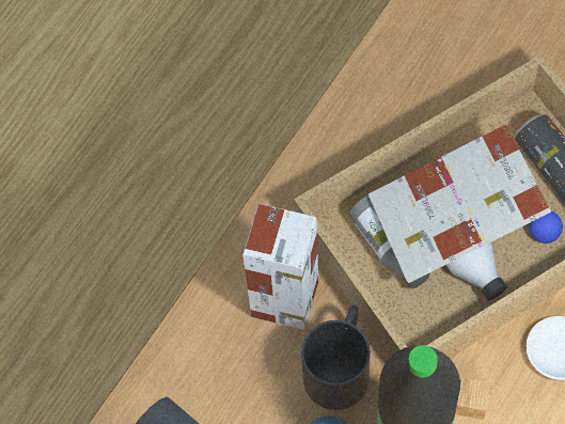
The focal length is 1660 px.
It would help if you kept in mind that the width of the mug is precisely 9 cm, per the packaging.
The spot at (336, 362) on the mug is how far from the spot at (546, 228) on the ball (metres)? 0.33
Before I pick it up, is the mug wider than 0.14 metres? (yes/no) No.
